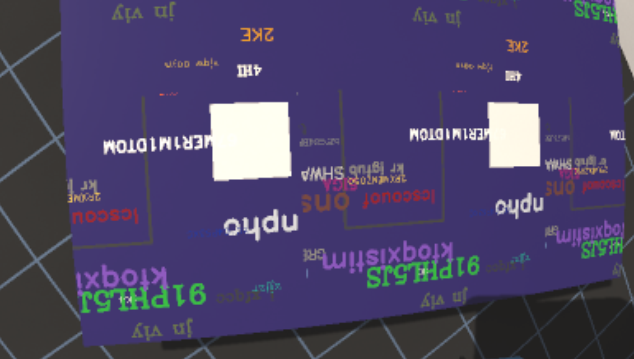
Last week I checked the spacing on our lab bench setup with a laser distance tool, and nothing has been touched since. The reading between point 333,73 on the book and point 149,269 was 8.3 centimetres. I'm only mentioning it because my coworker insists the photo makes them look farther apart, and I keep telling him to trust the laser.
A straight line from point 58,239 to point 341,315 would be 10.1 centimetres long.
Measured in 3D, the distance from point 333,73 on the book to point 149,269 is 8.3 centimetres.
